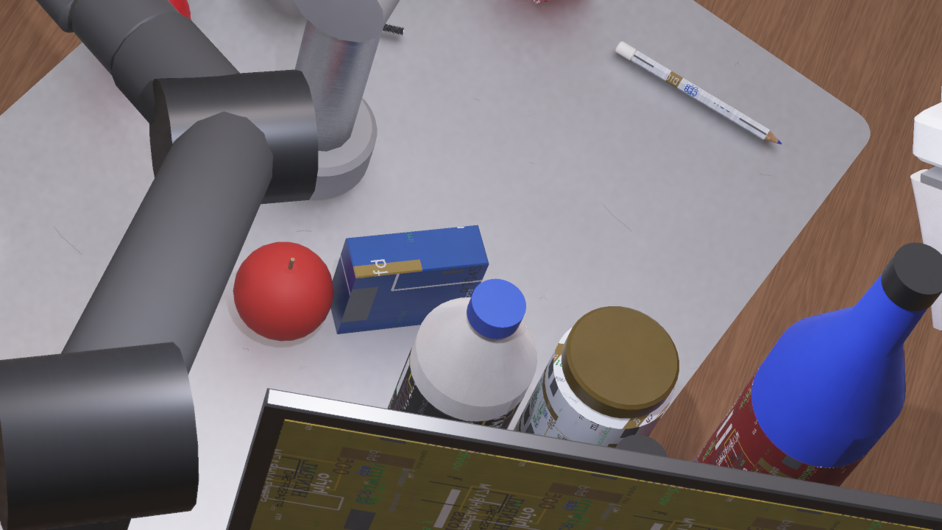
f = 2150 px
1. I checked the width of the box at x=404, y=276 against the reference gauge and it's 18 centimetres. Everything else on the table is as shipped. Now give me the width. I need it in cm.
18 centimetres
